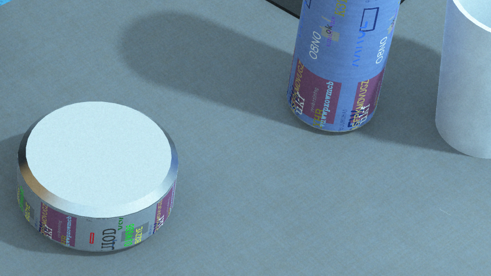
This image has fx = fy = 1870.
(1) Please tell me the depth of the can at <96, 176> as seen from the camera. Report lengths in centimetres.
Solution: 97.8
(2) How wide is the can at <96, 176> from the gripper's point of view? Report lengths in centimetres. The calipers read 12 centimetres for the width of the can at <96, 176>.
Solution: 12
